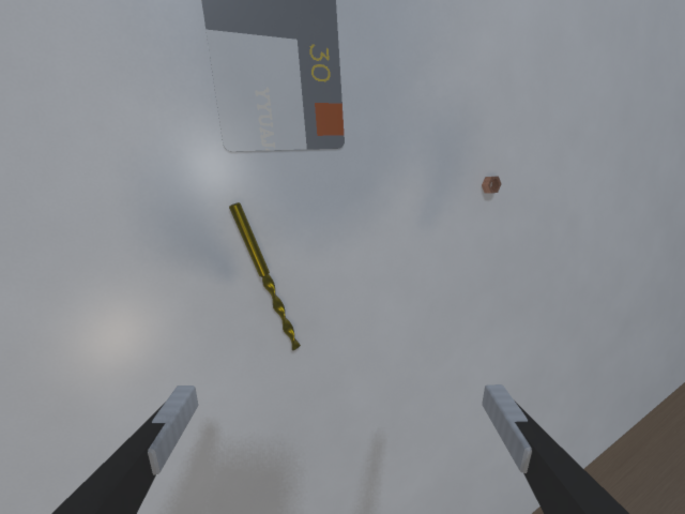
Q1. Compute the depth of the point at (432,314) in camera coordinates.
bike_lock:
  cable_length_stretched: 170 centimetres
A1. about 19.2 centimetres

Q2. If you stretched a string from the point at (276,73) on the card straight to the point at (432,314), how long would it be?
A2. about 15.2 centimetres

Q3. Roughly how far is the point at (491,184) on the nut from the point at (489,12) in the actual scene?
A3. about 9 centimetres

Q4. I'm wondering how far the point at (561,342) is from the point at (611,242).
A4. about 9.1 centimetres

